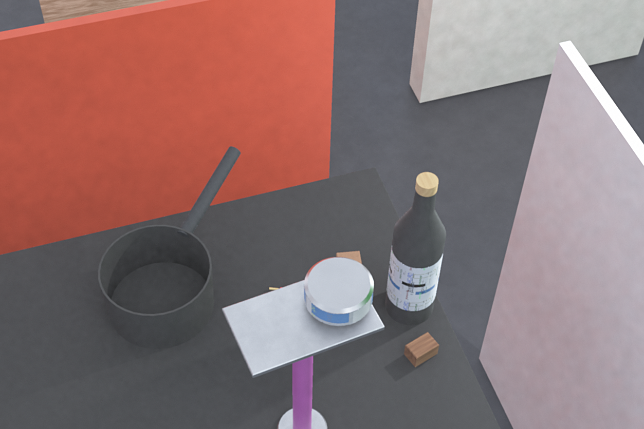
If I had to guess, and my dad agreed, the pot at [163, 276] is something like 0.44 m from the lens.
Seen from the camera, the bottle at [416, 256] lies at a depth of 1.49 m.
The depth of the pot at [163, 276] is 1.68 m.
